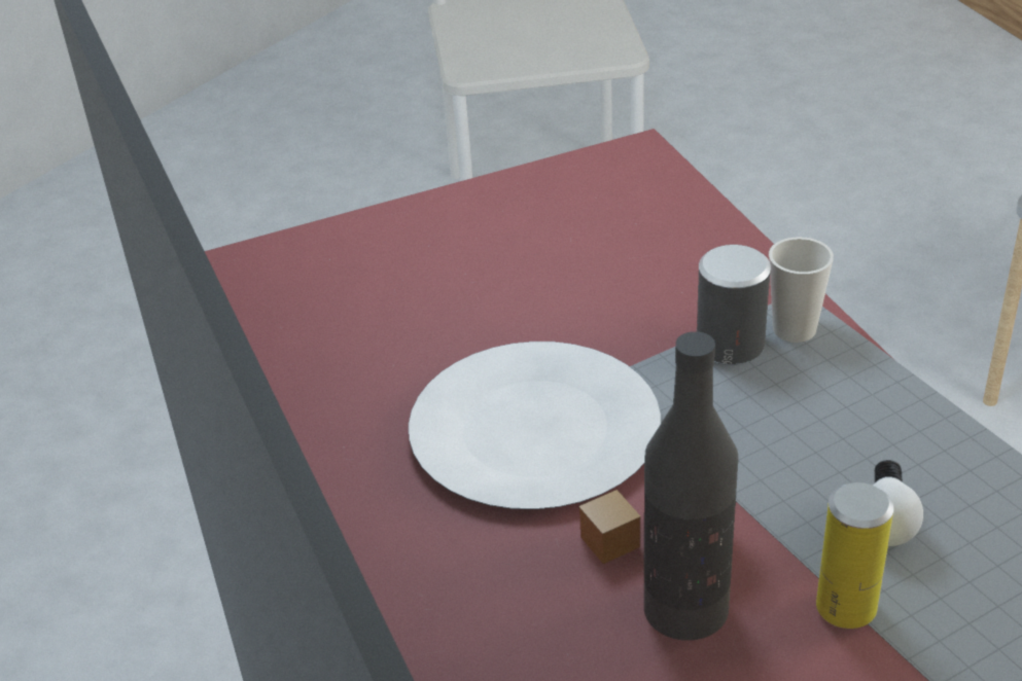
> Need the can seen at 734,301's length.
126 mm
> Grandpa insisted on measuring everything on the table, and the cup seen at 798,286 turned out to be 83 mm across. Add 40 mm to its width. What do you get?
123 mm
